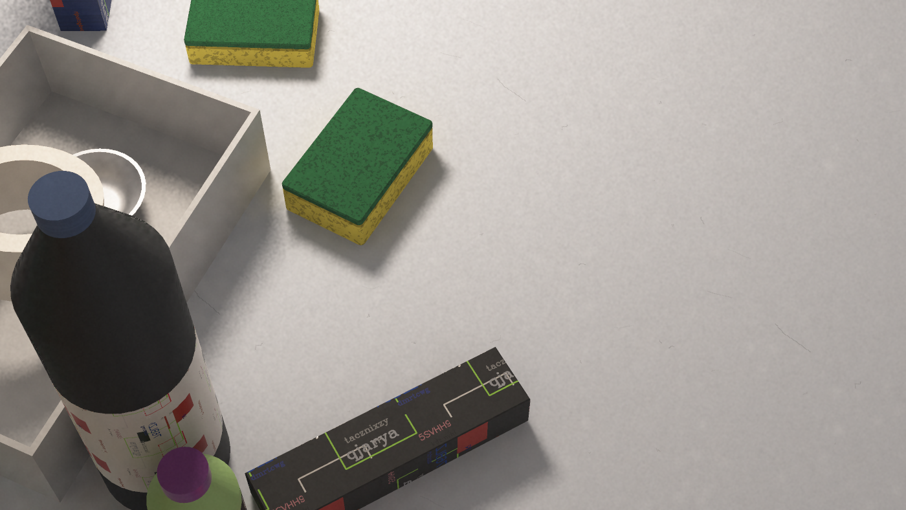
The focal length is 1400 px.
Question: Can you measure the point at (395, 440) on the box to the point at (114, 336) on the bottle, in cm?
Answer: Around 24.8 centimeters.

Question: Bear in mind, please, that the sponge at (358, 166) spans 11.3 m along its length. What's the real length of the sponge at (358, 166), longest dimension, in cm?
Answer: Roughly 11.3 centimeters. The 11.3 m figure must have the wrong number or unit.

